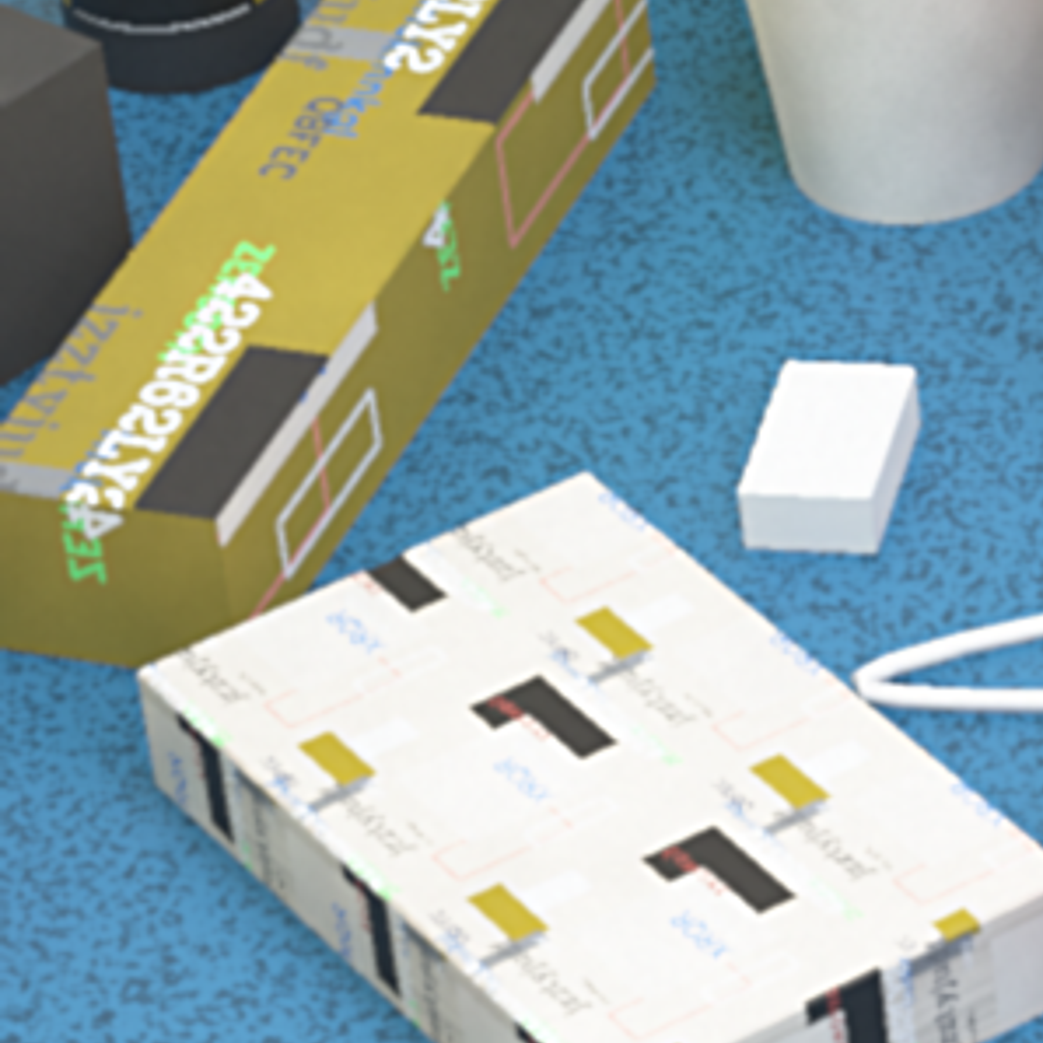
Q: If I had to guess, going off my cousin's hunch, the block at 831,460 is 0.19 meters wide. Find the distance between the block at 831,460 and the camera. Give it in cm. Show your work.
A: Actual size ≈ 2.7 cm
Opposite edges: (752, 453), (903, 462)
Size in pixels = sqrt((903 - 752)^2 + (462 - 453)^2) = 151 px
Focal length ≈ 9140 px
Distance from the camera = focal length * actual size / size in pixels = 9140 * 2.7 / 151 = 163.4 cm
